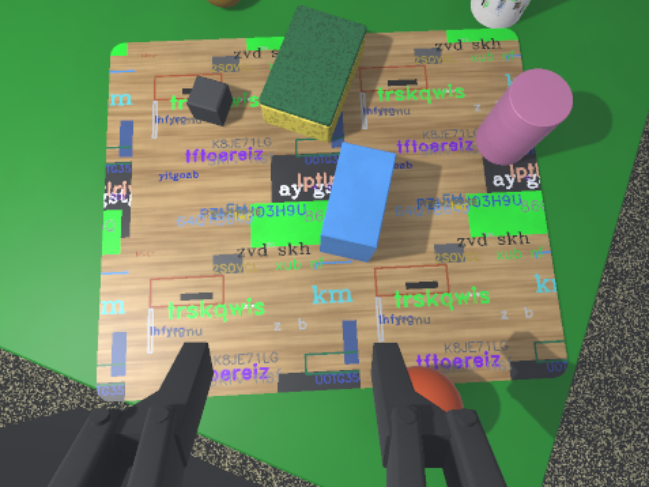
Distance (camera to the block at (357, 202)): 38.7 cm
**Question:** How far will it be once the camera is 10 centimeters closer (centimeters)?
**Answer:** 28.7 centimeters

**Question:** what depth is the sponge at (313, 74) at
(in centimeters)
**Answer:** 44.7 centimeters

